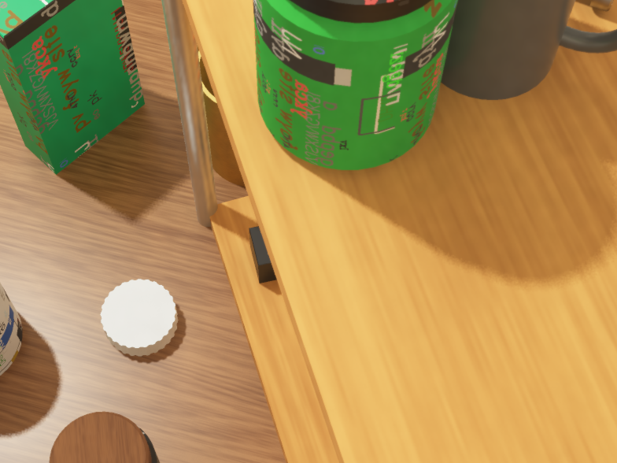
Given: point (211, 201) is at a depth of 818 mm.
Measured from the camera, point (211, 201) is 818 mm away.
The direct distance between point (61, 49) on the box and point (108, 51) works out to 52 mm.
